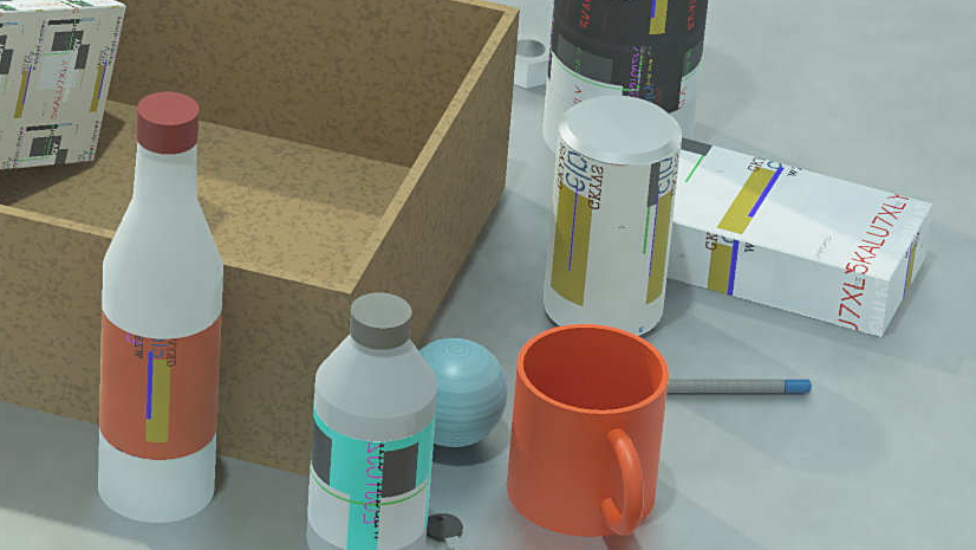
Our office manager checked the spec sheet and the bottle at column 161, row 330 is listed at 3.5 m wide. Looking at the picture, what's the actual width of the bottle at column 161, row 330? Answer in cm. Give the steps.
3.5 m can't be right, so I'll go by the picture.
Distance ≈ 209.9 cm
Edges: (102, 305), (221, 309)
Apparent size = √((221 − 102)² + (309 − 305)²) = 119 px
Focal length ≈ 4230 px
Actual size = distance × apparent size ÷ focal length = 209.9 × 119 ÷ 4230 = 5.9 cm
